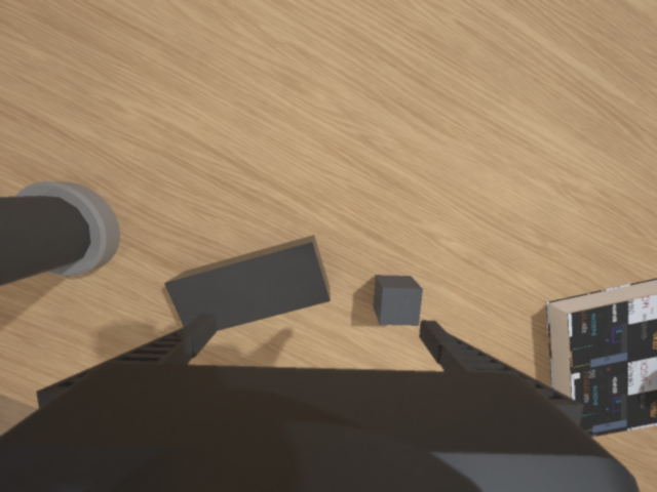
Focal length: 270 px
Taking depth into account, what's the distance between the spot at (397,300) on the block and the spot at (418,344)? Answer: Around 8.7 cm, point to point.
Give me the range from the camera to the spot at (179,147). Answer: Approximately 24.9 cm.
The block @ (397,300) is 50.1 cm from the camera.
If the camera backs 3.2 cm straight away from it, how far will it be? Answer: That comes to 53.3 cm.
